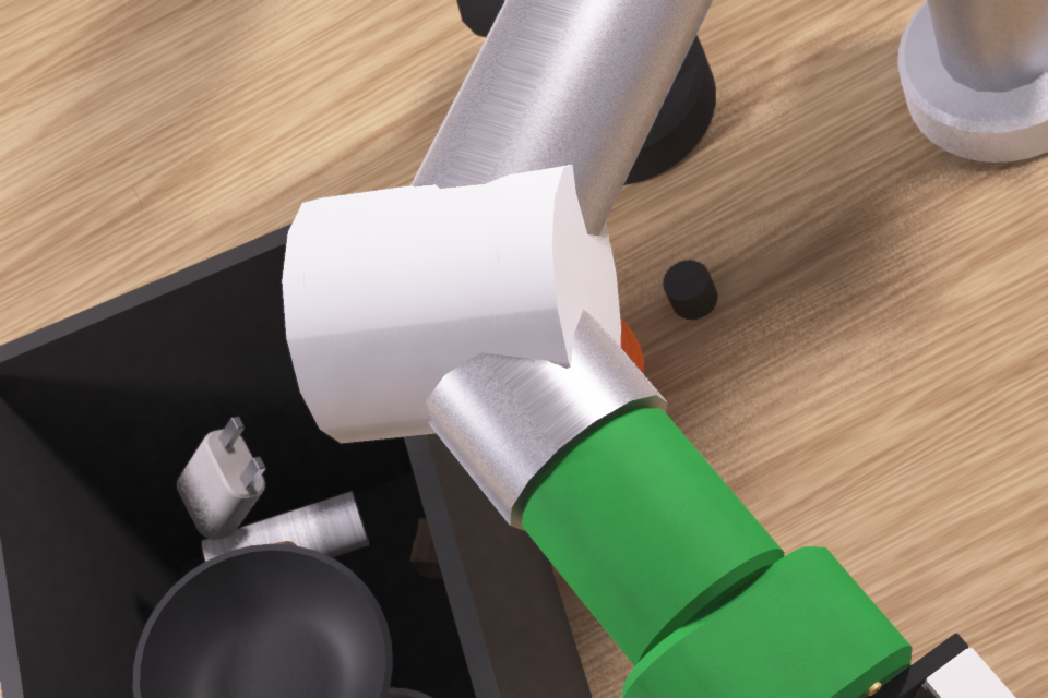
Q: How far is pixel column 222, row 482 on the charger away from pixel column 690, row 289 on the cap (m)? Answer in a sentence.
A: In the real scene, pixel column 222, row 482 on the charger and pixel column 690, row 289 on the cap are separated by 0.284 m, point to point.
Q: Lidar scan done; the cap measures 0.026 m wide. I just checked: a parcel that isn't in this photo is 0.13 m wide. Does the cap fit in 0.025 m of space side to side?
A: no
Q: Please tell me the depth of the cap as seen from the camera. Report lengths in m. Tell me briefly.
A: The cap is at a depth of 1.199 m.
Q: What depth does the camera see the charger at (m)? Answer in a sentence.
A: The camera sees the charger at a depth of 1.038 m.
